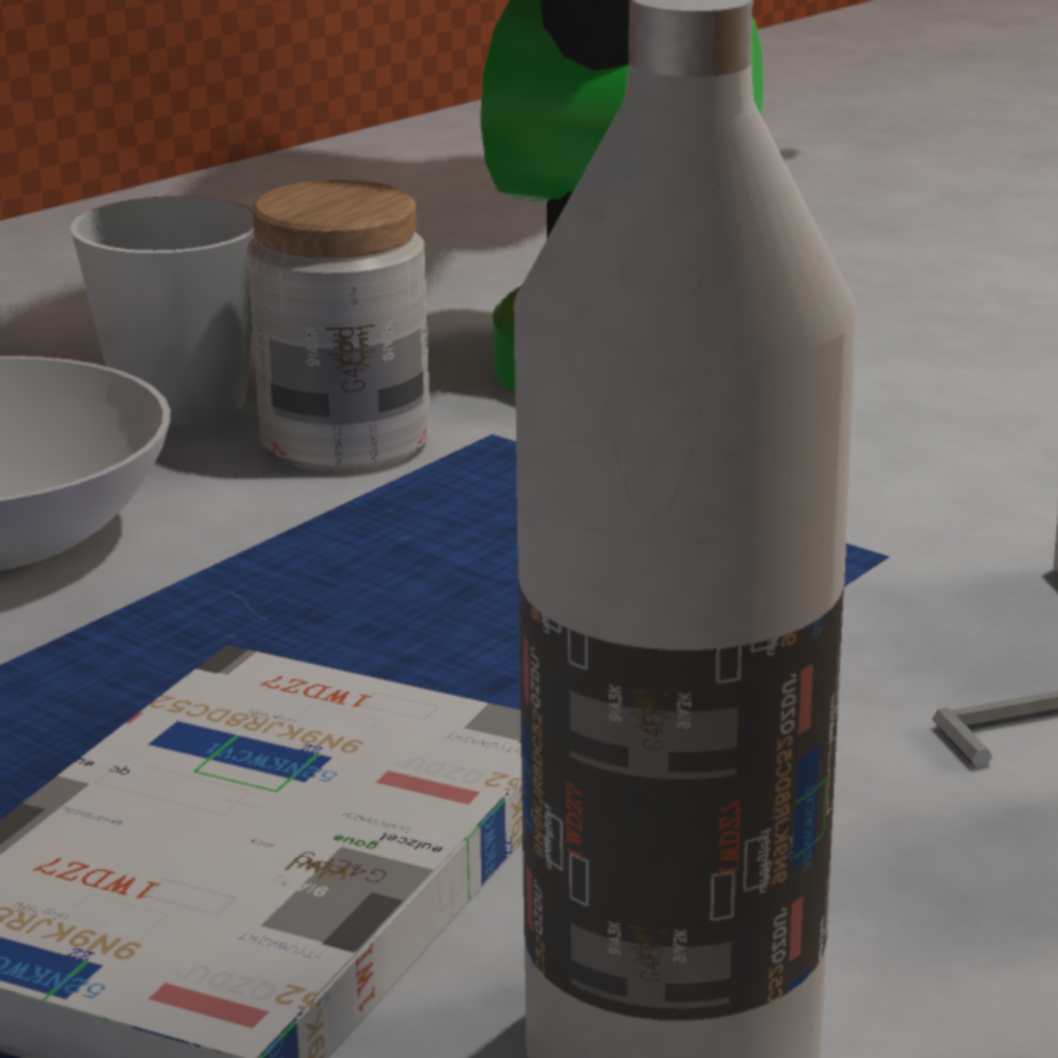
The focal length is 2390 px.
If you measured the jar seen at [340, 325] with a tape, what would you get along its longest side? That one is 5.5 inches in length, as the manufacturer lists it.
5.5 inches
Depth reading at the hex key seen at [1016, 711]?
about 36.9 inches
